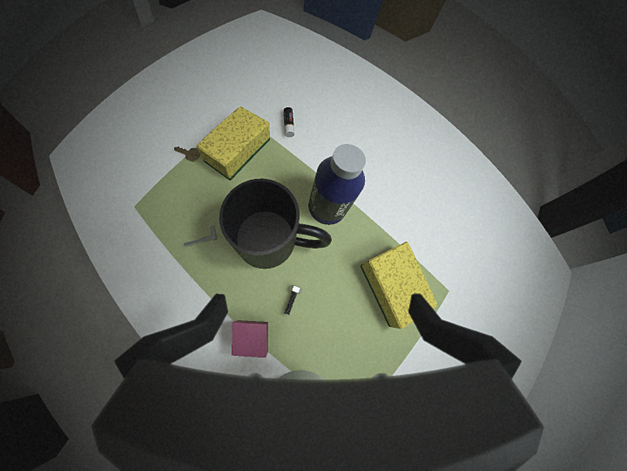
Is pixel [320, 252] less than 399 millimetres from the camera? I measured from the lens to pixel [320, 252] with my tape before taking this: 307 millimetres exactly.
Yes.
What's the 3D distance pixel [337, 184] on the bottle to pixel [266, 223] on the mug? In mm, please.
114 millimetres.
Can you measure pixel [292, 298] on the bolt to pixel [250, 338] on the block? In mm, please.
67 millimetres.
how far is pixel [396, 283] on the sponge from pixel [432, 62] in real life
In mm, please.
1938 millimetres.
